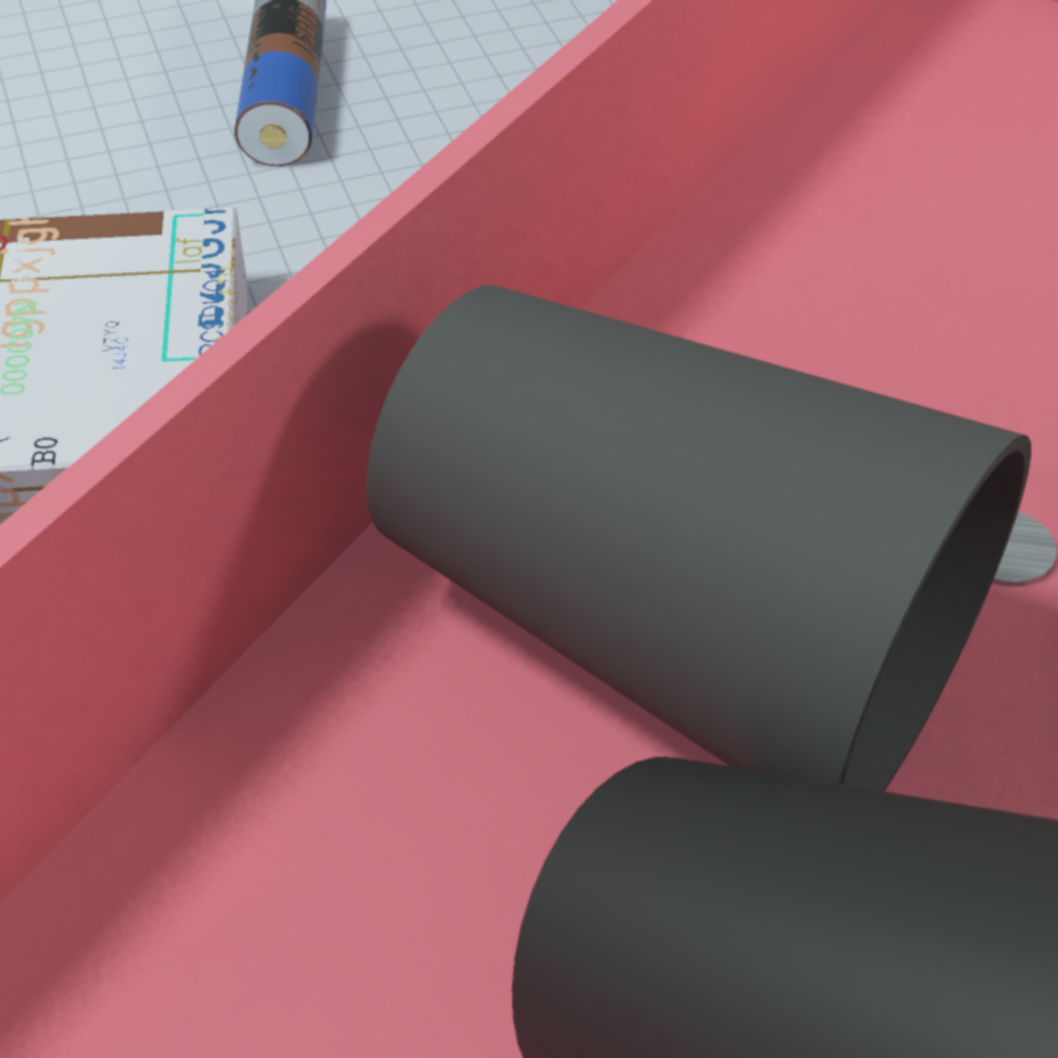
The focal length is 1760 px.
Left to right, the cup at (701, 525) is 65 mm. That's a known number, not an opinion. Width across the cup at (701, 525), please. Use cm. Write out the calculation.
Real span = 6.5 cm (your figure)
No estimate is needed, so the answer is 6.5 cm.
